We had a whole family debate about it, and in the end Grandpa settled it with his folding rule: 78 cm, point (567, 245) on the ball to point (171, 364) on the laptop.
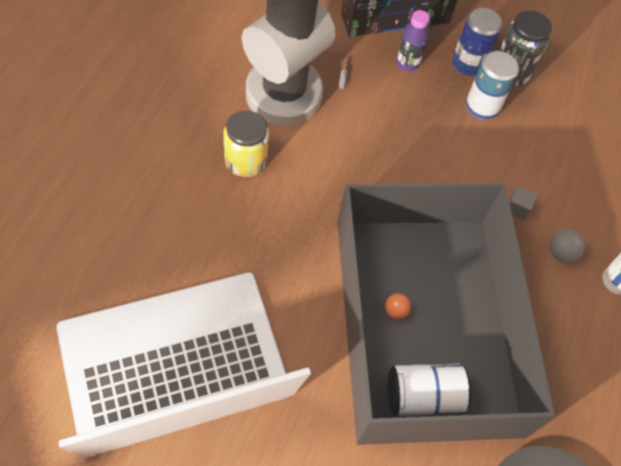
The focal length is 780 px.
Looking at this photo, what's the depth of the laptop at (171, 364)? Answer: 137.9 cm.
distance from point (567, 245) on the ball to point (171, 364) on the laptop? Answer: 78 cm.
